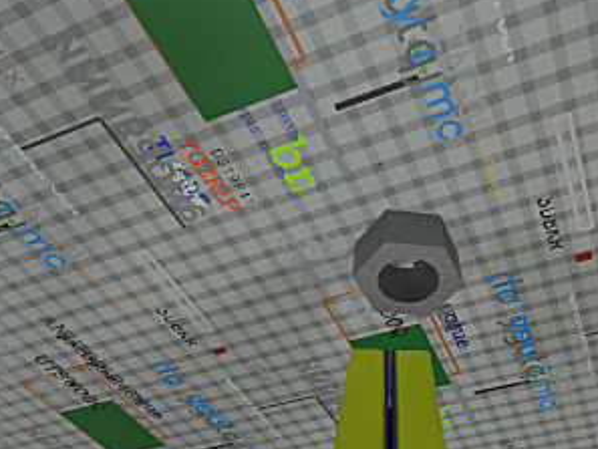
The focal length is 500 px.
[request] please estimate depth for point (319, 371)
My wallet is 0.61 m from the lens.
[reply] About 0.228 m.
